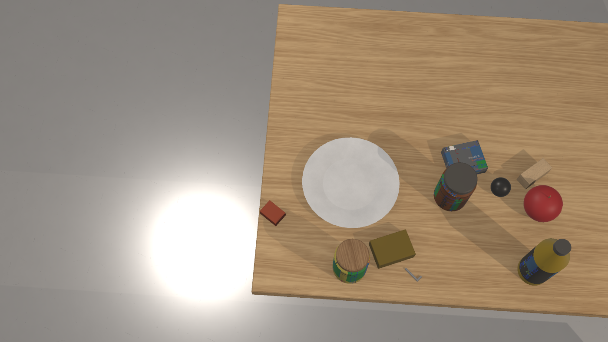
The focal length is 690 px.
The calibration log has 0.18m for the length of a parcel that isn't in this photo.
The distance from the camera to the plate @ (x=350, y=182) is 1.5m.
